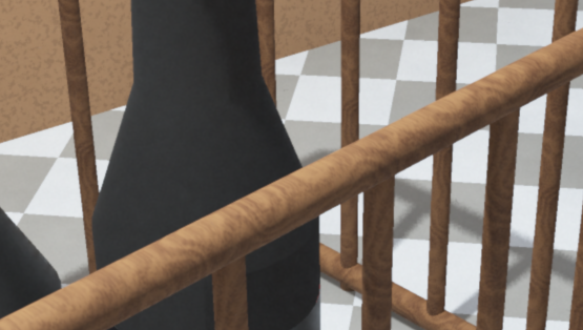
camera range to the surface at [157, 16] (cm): 30.9
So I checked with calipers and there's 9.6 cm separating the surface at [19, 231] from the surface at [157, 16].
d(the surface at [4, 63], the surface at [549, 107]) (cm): 34.8
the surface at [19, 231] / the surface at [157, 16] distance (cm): 9.6
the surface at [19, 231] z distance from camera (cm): 39.9
